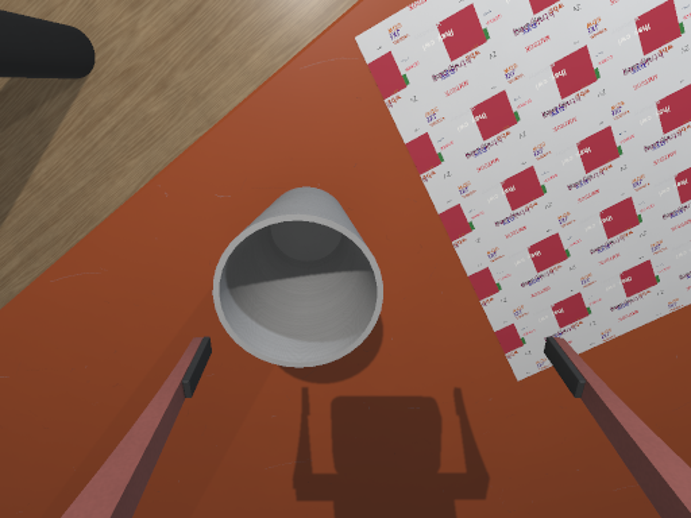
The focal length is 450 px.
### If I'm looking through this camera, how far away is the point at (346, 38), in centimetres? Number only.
27.6

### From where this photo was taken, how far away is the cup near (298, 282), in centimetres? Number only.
29.7

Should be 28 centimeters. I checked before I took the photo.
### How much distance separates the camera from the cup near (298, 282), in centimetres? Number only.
28

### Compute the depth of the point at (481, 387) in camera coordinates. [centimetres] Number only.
35.7

